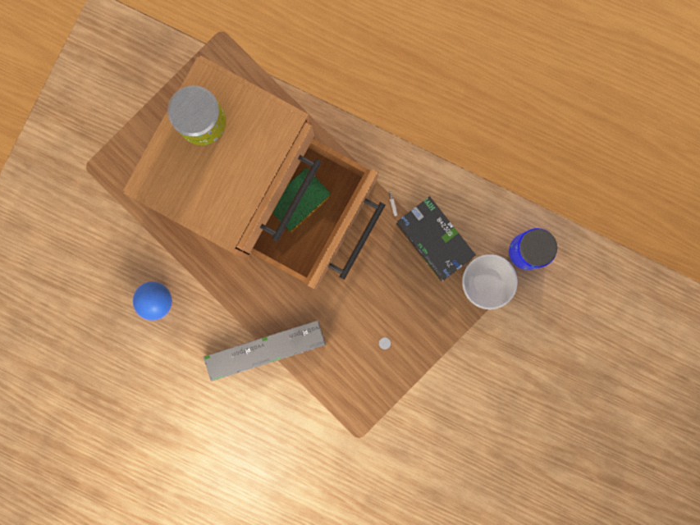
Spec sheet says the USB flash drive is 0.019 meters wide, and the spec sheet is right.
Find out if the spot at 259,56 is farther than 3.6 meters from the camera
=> no
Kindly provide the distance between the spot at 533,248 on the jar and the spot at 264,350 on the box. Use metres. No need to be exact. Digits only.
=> 0.5
